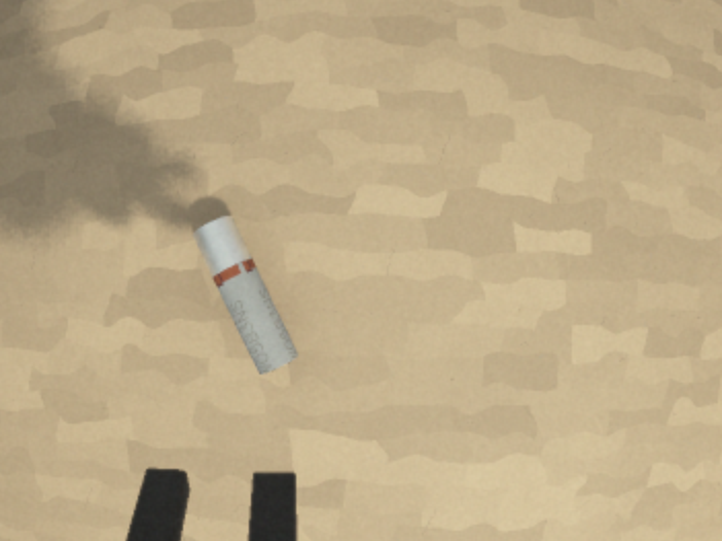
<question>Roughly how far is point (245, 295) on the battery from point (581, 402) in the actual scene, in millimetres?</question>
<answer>160 millimeters</answer>
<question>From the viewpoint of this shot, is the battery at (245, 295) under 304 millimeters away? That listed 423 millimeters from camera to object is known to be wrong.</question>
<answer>yes</answer>
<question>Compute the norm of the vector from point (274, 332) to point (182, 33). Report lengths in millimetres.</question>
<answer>148 millimeters</answer>
